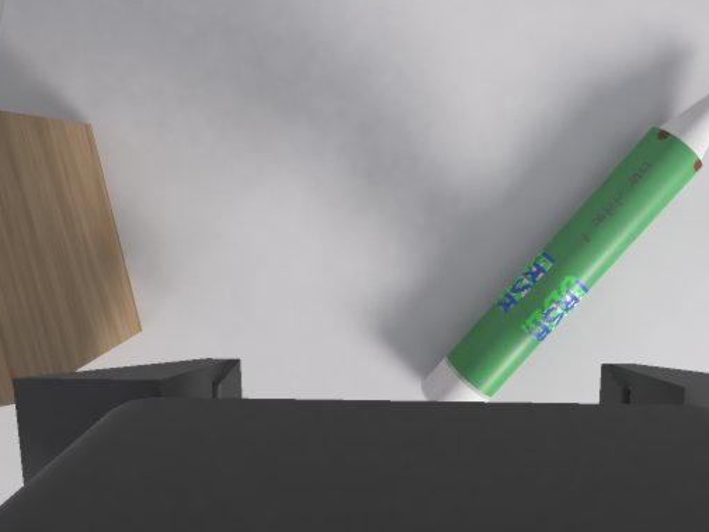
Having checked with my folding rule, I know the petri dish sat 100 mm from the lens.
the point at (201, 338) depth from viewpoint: 185 mm
